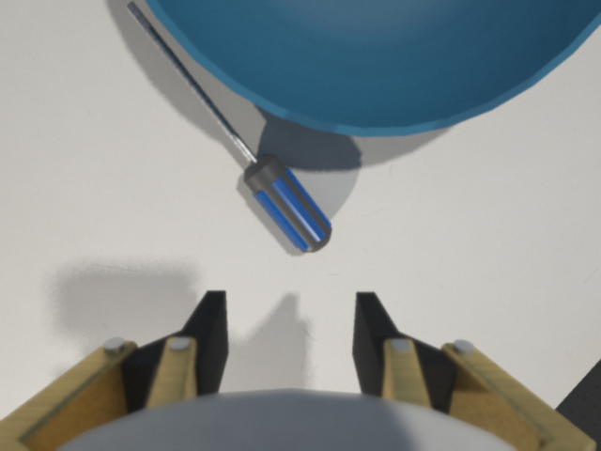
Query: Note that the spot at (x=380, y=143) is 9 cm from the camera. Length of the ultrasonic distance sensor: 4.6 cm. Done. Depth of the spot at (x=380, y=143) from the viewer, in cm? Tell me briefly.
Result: From what you told me, 9 cm.
